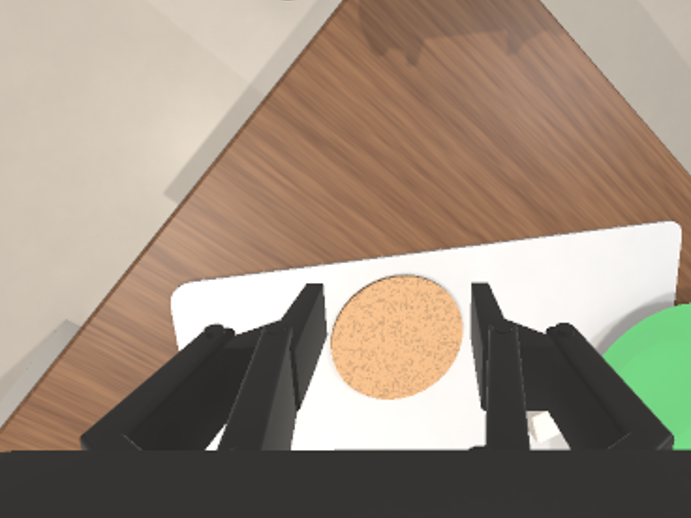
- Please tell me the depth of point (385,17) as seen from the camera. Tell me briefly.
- Along the camera's viewing axis, point (385,17) is 13 inches out.
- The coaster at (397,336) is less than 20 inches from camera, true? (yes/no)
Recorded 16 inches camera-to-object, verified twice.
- yes
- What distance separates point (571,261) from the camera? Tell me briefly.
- In camera coordinates, point (571,261) has a depth of 16 inches.
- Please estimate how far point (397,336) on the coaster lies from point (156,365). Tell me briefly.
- Going straight from point (397,336) on the coaster to point (156,365) covers 7 inches.
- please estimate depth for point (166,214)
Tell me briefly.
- Along the camera's viewing axis, point (166,214) is 41 inches out.
